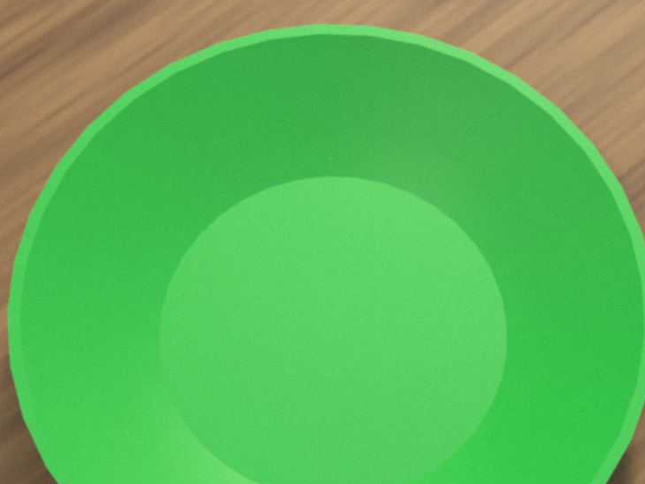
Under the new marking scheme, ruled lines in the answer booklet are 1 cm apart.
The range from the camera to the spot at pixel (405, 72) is 44 cm.
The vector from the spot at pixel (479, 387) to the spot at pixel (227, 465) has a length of 7 cm.
